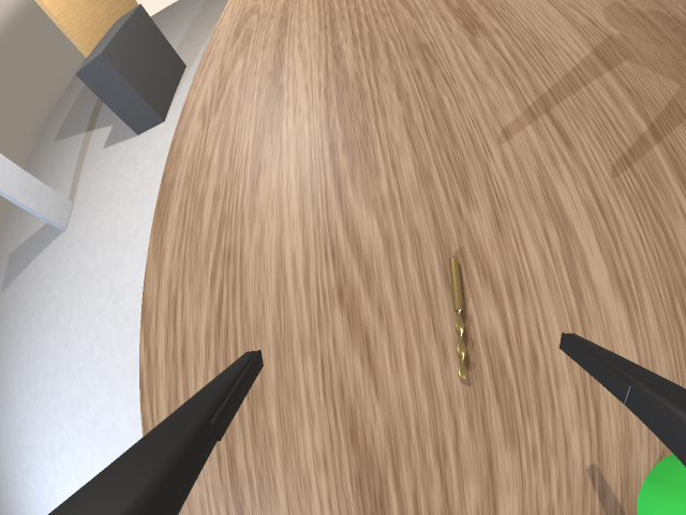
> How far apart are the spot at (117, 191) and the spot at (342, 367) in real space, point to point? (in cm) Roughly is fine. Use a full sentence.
The straight-line distance between the spot at (117, 191) and the spot at (342, 367) is 204 cm.
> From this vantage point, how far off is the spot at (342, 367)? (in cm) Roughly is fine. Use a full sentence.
Measured from the camera, the spot at (342, 367) is 17 cm away.
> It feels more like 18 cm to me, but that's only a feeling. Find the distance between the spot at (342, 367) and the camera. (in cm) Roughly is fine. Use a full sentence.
The camera sees the spot at (342, 367) at a depth of 17 cm.
